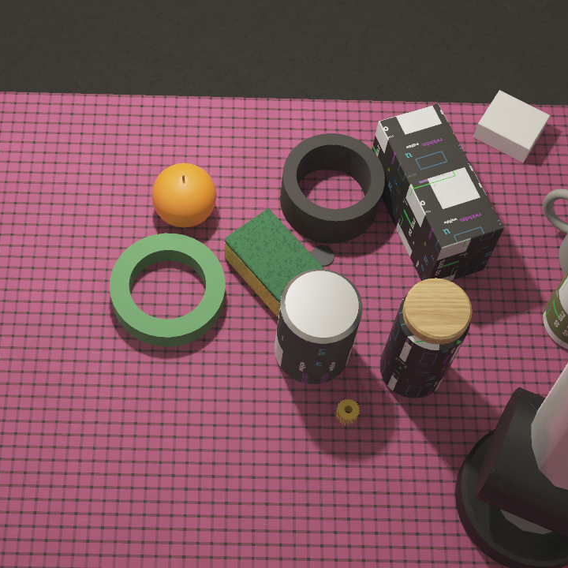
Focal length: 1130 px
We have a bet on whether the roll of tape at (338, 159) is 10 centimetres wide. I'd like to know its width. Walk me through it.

Depth ≈ 113.4 cm
Endpoints: (283, 176), (379, 200)
Size in pixels = √((379 − 283)² + (200 − 176)²) = 99 px
Physical size = depth × size in pixels ÷ focal length = 113.4 × 99 ÷ 1130 = 9.9 cm
